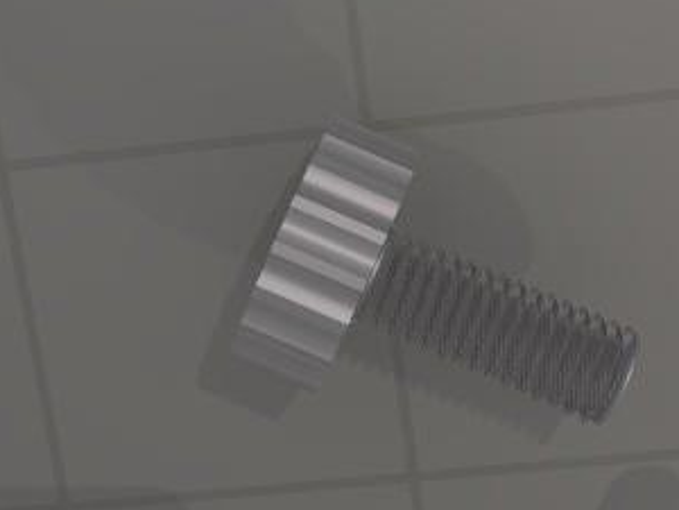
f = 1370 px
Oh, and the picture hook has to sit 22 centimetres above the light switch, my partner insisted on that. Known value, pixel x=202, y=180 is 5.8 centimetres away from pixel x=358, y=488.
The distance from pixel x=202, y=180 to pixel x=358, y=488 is 5.8 centimetres.
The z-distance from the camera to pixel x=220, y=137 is 21.9 centimetres.
